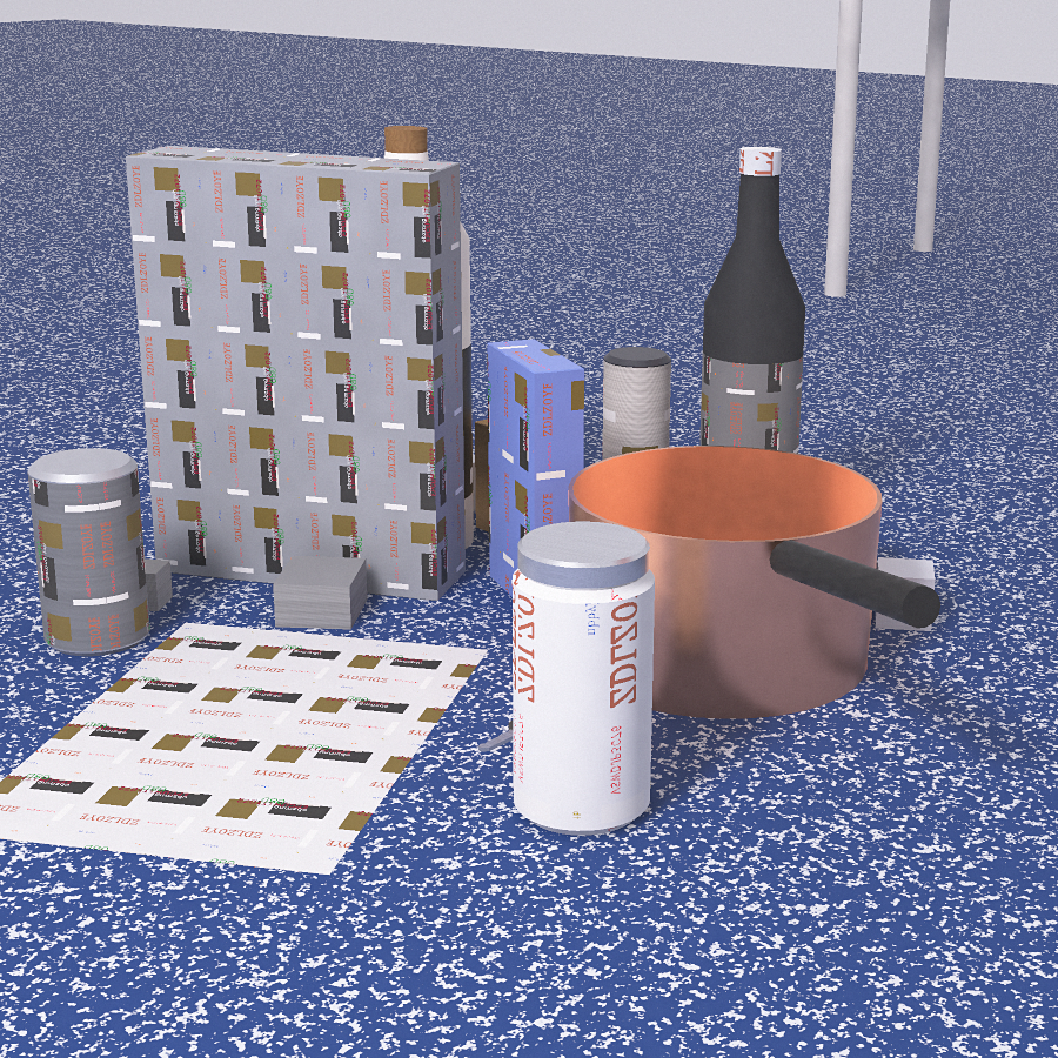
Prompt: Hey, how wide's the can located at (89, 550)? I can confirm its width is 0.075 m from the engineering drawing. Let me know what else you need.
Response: 0.075 m

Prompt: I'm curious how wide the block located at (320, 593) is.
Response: 0.072 m

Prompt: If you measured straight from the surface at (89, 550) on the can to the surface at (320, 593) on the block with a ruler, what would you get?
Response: 0.176 m

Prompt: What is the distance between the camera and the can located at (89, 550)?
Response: 1.313 m

